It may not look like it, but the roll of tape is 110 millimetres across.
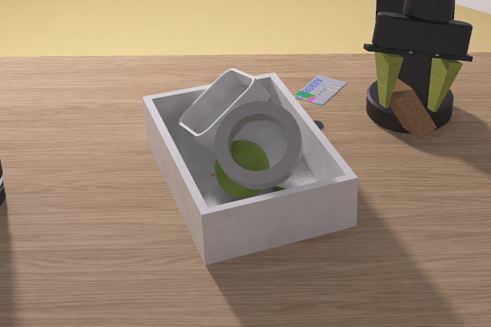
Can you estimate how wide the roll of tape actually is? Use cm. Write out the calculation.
True size = 11.0 cm (your figure)
No estimate is needed, so the answer is 11.0 cm.
